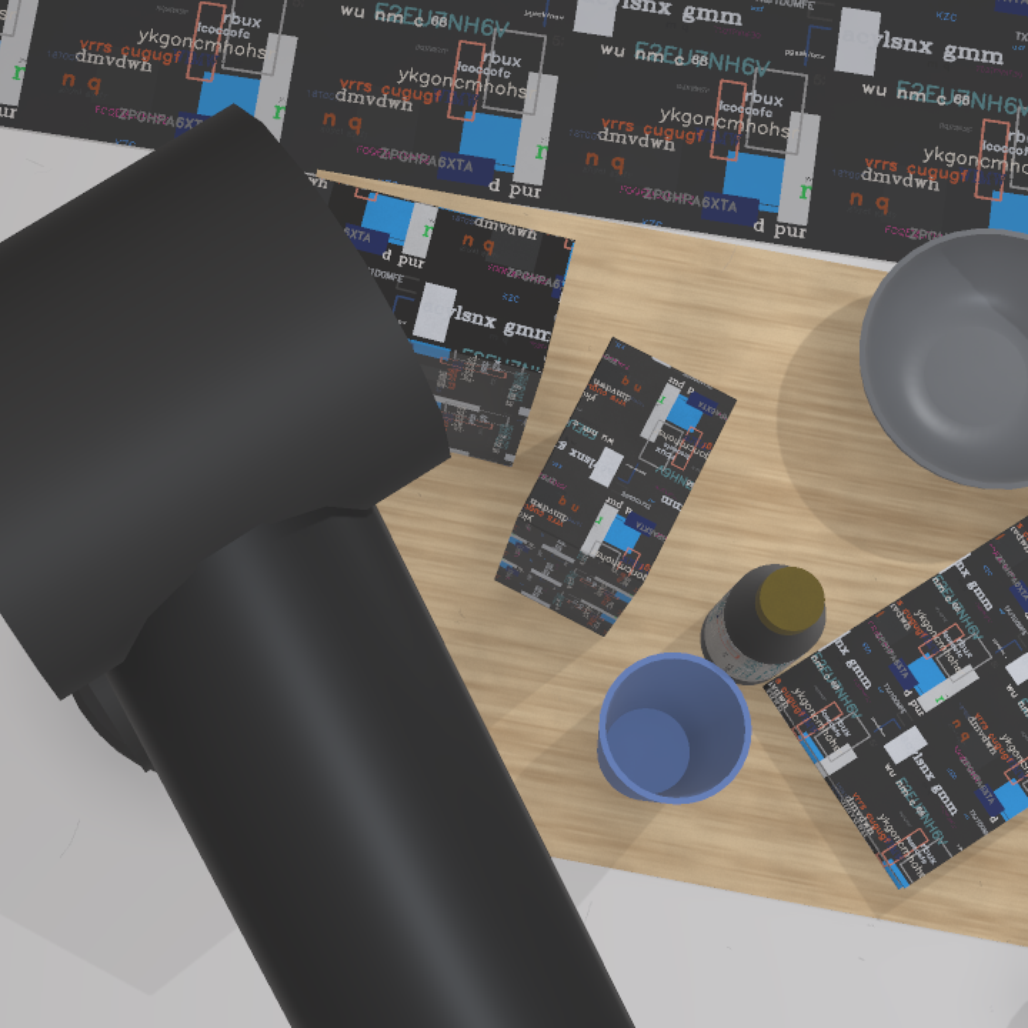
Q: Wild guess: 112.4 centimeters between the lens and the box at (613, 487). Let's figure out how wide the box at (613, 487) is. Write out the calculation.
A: Depth ≈ 106.7 cm
Endpoints: (550, 456), (675, 520)
Size in pixels = √((675 - 550)² + (520 - 456)²) = 140 px
Focal length ≈ 2370 px
Actual size = depth · size in pixels / focal length = 106.7 · 140 / 2370 = 6.3 cm
